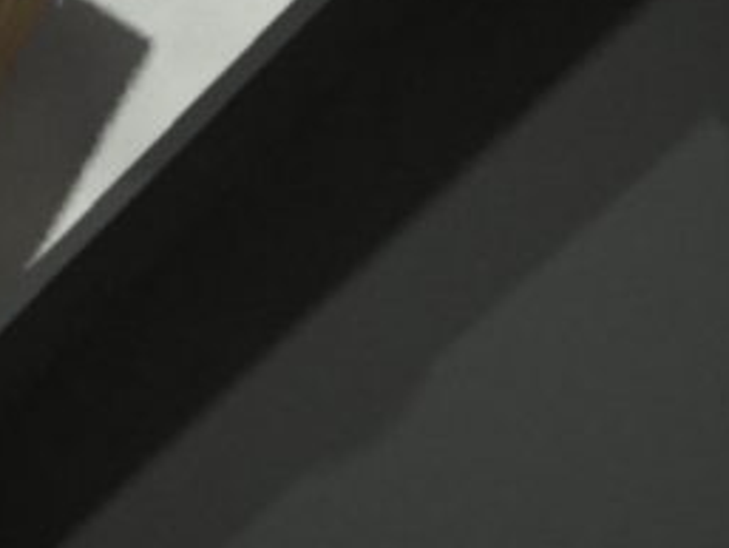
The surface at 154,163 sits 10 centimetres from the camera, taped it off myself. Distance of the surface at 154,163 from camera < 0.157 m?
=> yes
